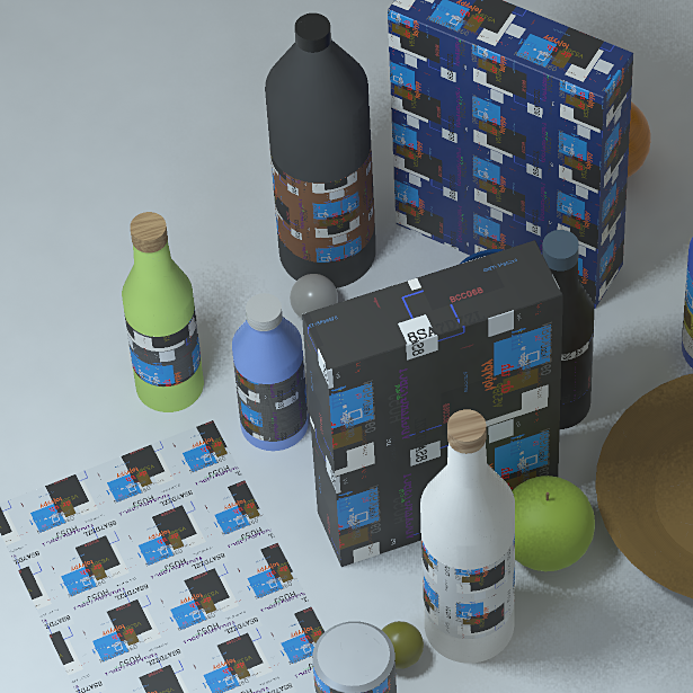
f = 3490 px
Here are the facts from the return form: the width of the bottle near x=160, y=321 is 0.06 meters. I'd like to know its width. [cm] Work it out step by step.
True size = 6.0 cm, as given
No estimate is needed, so the answer is 6.0 cm.
